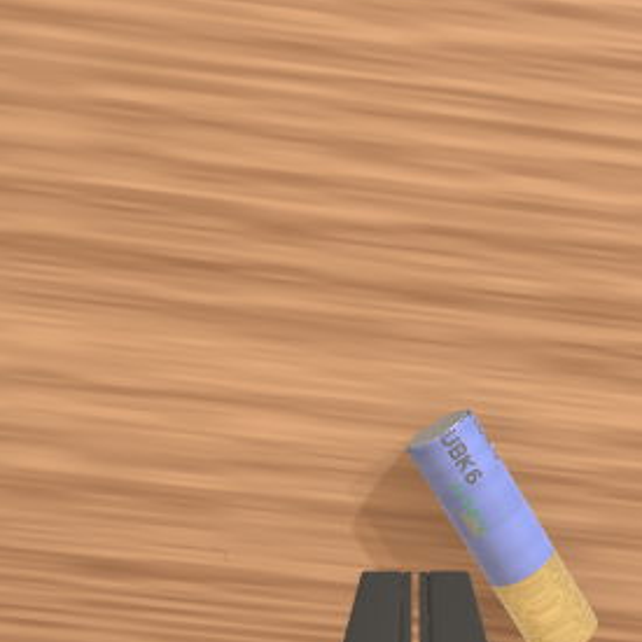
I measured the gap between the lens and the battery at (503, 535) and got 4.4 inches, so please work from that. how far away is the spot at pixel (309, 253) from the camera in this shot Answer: Depth: 4.8 inches.
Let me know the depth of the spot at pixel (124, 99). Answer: 4.8 inches from the camera.
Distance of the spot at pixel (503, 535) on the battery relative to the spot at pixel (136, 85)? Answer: Straight line: 3 inches.
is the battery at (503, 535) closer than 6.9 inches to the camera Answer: Yes.
